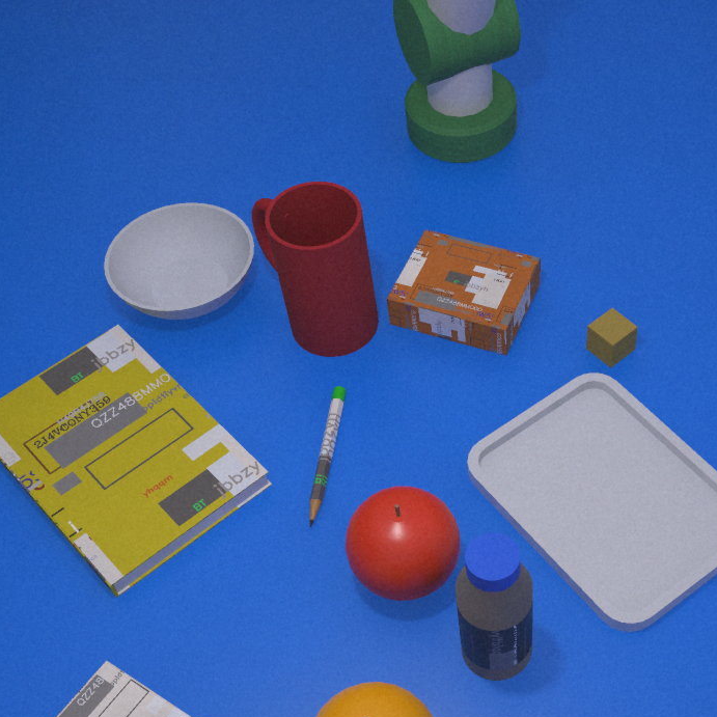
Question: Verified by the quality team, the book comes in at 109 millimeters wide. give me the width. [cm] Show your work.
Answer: Actual size = 10.9 cm, as given
Answer: 10.9 cm
